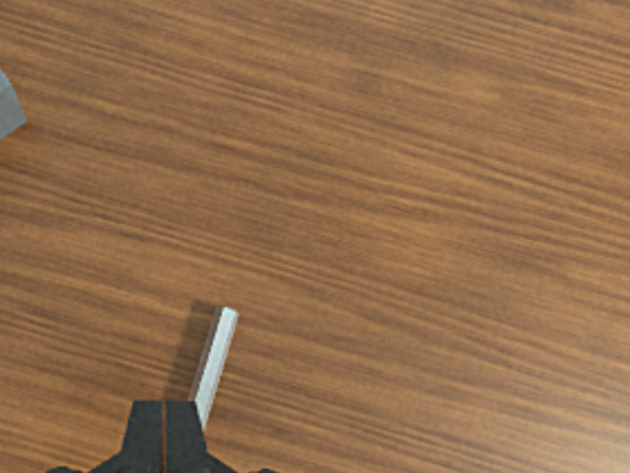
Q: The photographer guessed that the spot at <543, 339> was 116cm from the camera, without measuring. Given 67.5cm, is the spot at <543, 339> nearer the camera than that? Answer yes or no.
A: yes
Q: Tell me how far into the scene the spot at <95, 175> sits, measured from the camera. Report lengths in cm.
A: 23.9cm
